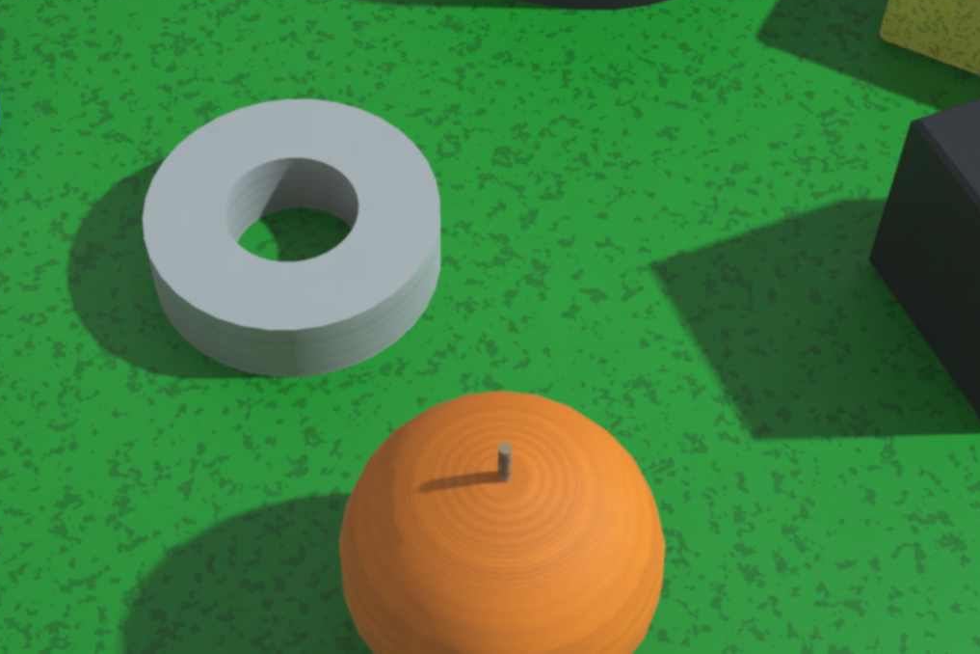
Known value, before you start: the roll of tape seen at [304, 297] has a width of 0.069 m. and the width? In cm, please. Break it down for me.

Physical size ≈ 6.9 cm, as given
No estimate is needed, so the answer is 6.9 cm.
